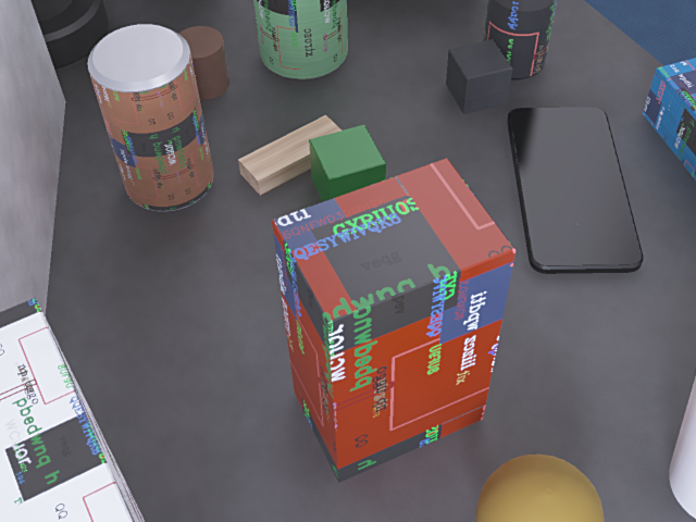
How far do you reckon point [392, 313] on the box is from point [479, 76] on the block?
33.2 cm
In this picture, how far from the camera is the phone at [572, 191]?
66.7 cm
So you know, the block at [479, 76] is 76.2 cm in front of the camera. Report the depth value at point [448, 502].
57.5 cm
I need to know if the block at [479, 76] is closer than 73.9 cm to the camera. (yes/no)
no
